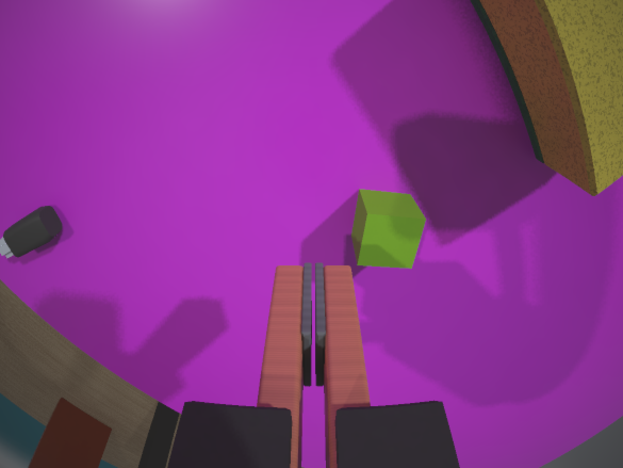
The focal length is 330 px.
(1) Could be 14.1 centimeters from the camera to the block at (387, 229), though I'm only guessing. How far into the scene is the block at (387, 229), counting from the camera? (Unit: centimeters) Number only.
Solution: 11.4
